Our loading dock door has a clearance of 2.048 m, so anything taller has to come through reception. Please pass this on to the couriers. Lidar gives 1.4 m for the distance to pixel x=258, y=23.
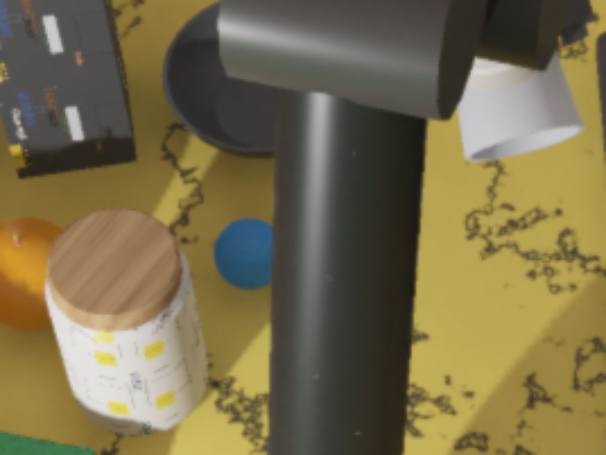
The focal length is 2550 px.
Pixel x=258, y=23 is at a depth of 1.4 m.
